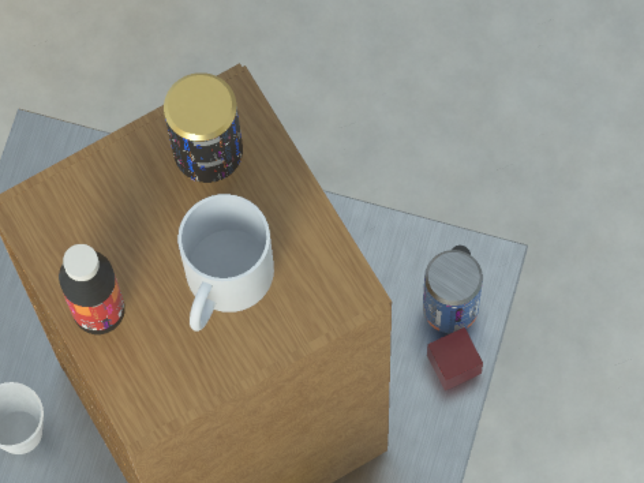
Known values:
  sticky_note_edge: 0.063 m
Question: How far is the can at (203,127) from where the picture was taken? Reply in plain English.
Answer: The can at (203,127) sits about 2.21 m away.

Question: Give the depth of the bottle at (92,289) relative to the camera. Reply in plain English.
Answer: Roughly 2.16 m from the viewpoint.

